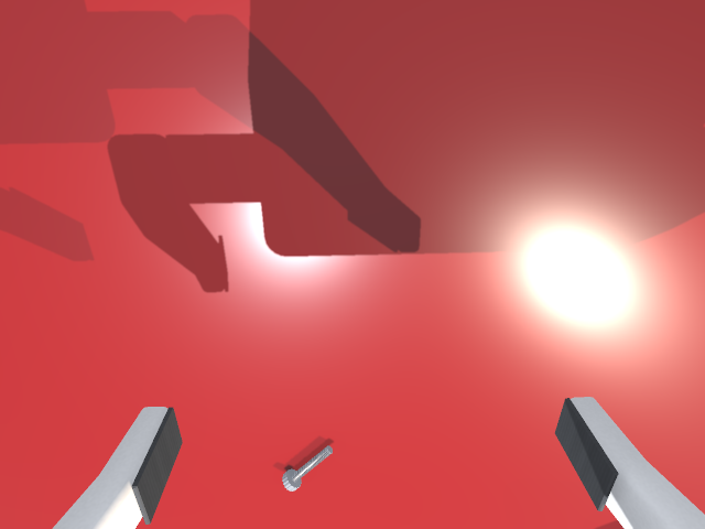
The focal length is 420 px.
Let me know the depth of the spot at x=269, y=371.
7.3 in.

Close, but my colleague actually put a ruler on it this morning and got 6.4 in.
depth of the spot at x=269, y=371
6.4 in.

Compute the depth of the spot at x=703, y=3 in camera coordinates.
4.5 in.

